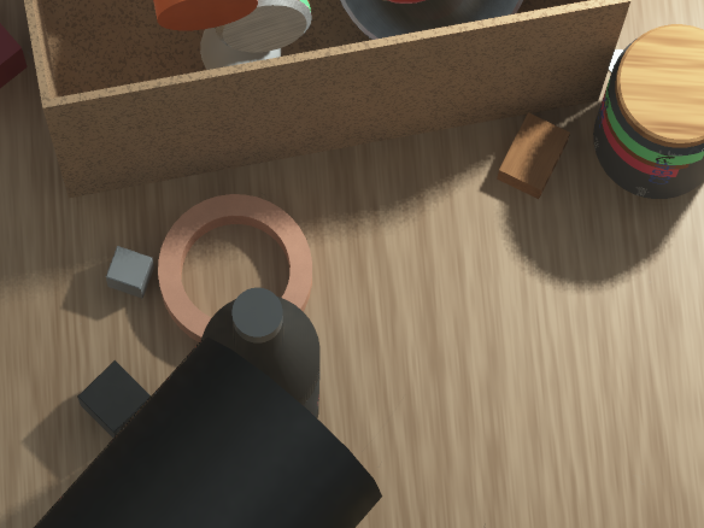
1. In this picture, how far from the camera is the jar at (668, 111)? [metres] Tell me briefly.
It's 1.98 m away.
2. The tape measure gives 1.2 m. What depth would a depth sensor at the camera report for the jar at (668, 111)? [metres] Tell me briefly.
It's 1.2 m.
